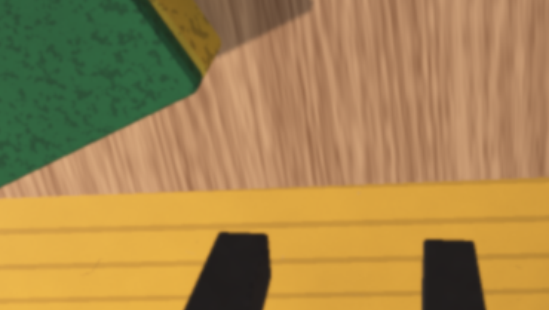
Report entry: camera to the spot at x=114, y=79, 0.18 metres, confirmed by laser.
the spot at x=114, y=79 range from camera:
0.18 metres
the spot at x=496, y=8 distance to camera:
0.18 metres
